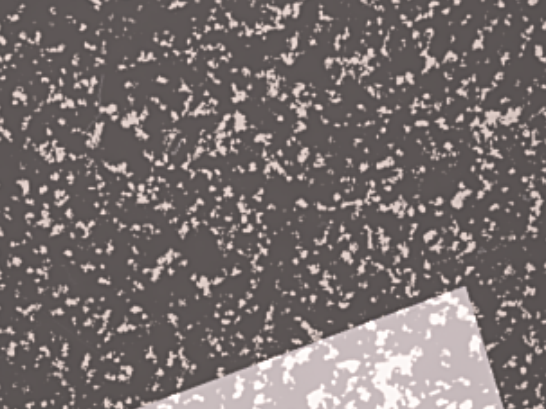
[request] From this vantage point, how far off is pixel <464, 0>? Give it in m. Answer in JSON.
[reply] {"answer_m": 0.204}
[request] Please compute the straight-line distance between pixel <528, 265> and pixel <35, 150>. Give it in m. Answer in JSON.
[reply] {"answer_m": 0.144}
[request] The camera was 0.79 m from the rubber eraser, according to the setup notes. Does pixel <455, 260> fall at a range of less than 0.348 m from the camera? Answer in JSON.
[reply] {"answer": true}
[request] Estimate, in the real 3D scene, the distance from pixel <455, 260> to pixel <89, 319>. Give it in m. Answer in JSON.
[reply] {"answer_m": 0.107}
